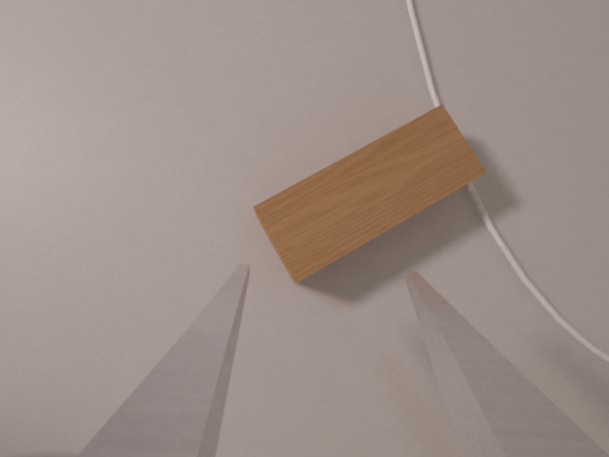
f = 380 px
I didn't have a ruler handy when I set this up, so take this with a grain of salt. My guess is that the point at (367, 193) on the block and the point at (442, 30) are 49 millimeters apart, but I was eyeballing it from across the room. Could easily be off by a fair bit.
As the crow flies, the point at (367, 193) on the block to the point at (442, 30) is 149 millimeters.
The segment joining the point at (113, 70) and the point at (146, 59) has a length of 23 millimeters.
